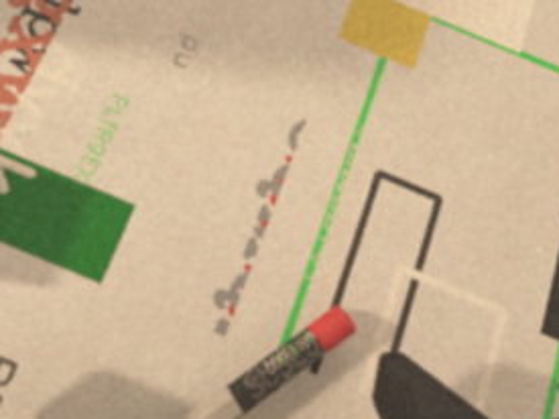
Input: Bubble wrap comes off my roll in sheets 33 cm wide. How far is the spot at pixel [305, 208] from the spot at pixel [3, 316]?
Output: about 10 cm
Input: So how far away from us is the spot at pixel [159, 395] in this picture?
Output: about 13 cm
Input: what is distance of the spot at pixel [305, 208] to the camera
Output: about 14 cm
